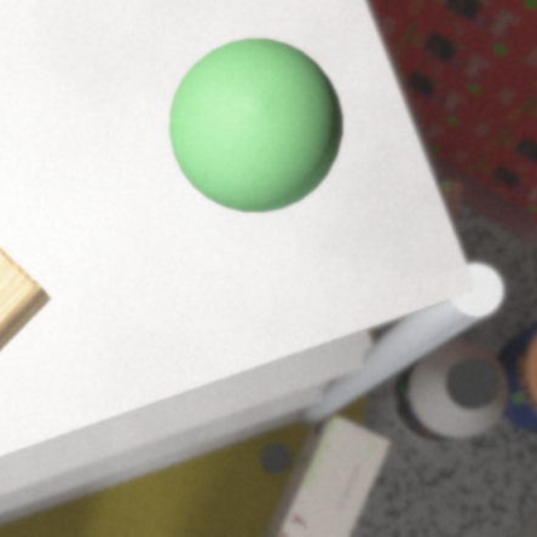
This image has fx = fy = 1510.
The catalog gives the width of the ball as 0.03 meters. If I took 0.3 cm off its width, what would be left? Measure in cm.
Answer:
2.7 cm
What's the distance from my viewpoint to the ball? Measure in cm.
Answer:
~25.2 cm
